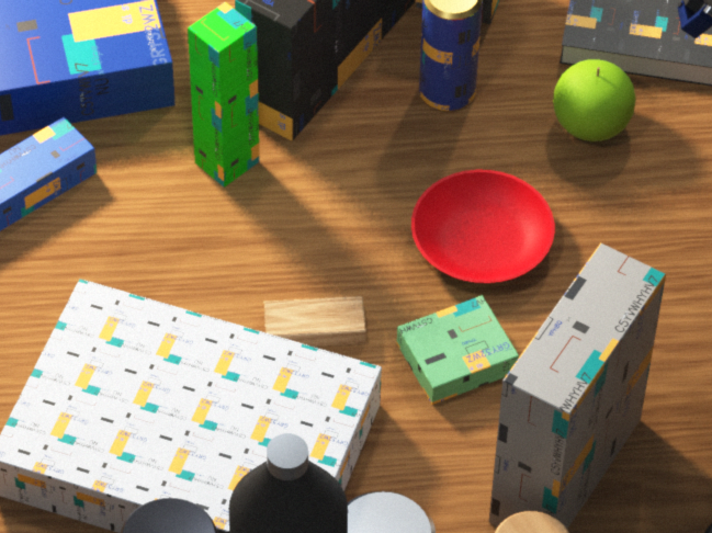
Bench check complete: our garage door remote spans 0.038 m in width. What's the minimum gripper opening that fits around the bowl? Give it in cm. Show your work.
Depth: about 244.1 cm
Opposite edges: (411, 226), (553, 226)
Size in pixels = 553 - 411 = 142 px
Focal length: about 2740 px
Physical size = depth * size in pixels / focal length = 244.1 * 142 / 2740 = 12.7 cm
